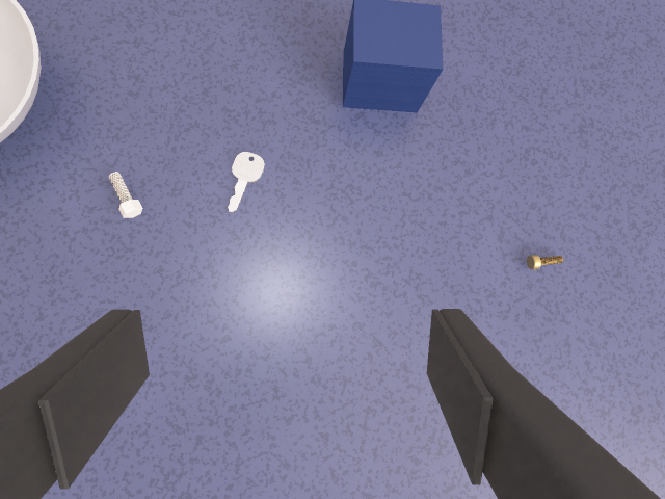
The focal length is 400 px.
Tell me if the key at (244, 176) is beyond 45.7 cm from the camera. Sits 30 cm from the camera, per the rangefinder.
no
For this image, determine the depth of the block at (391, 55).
approx. 27.1 cm
